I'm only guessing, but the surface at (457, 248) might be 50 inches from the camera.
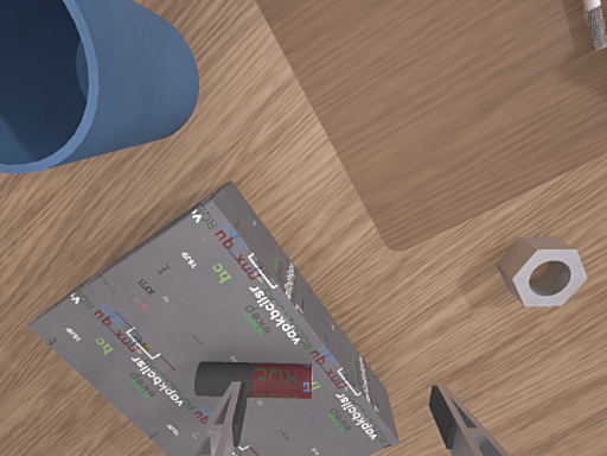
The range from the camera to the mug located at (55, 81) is 6.9 inches.
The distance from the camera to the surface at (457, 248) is 8.9 inches.
